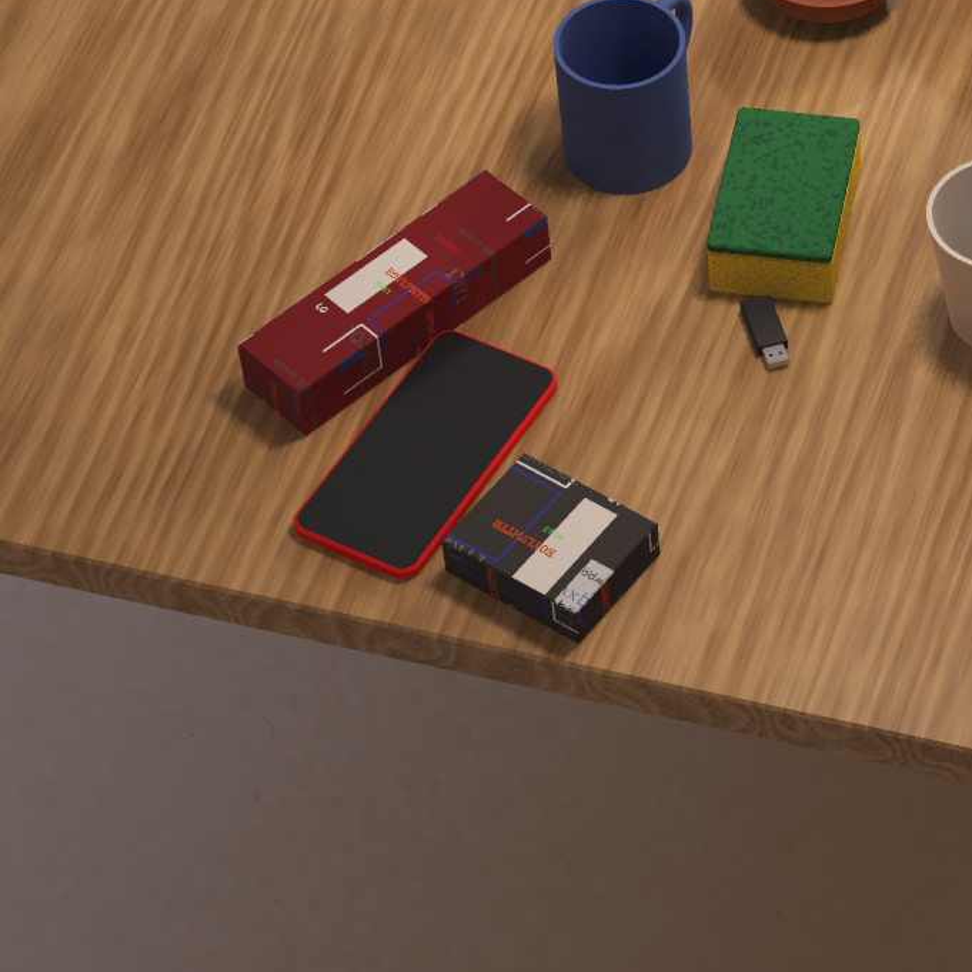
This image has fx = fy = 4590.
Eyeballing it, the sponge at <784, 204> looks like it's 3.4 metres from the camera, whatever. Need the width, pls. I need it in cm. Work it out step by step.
Depth ~ 253.6 cm
Opposite edges: (720, 191), (850, 218)
Size in pixels = sqrt((850 - 720)**2 + (218 - 191)**2) = 133 px
Real size = depth * size in pixels / focal length = 253.6 * 133 / 4590 = 7.3 cm
